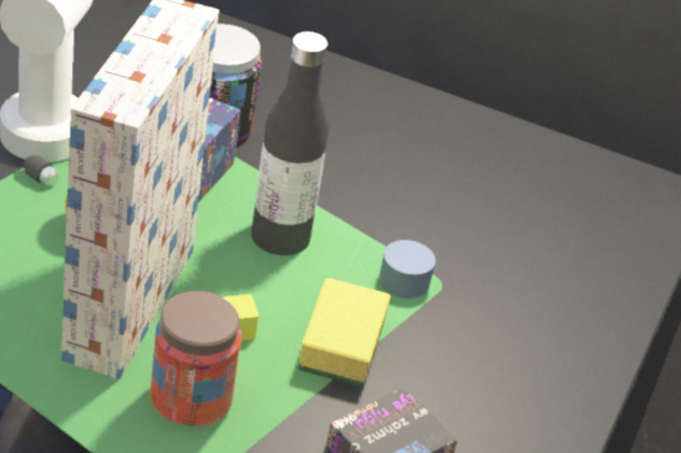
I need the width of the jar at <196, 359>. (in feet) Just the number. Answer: 0.2
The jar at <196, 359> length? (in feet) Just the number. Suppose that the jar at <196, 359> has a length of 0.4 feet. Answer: 0.4
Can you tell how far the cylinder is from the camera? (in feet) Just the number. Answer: 5.2
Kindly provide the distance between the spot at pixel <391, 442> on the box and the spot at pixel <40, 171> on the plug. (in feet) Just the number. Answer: 1.6
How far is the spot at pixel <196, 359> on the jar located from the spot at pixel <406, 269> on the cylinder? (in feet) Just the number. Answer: 1
